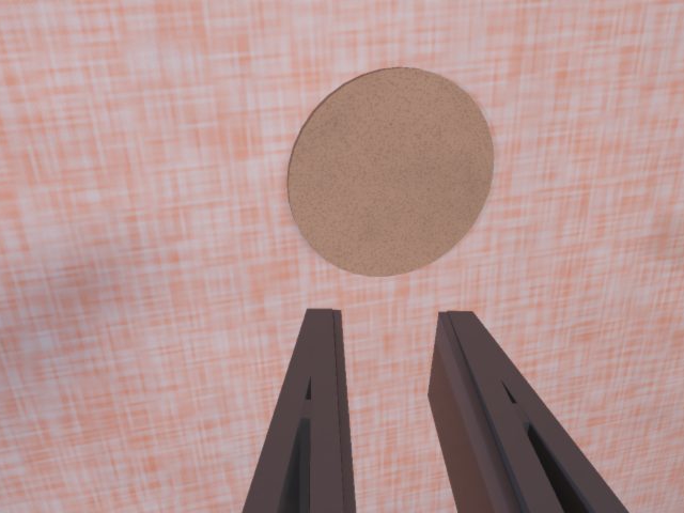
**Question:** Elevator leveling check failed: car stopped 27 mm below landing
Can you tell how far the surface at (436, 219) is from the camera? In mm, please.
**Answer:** 276

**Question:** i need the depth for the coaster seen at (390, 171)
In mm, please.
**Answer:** 260

